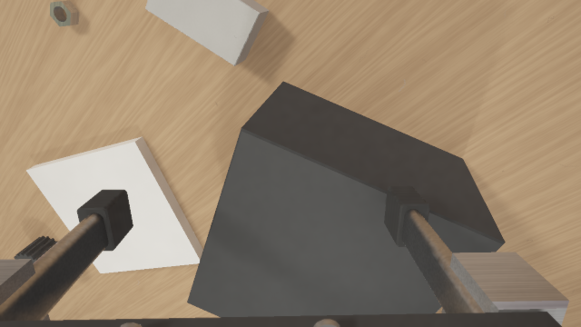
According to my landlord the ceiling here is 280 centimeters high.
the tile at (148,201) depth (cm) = 24
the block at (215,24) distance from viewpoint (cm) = 17
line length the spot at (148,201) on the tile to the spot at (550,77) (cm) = 25
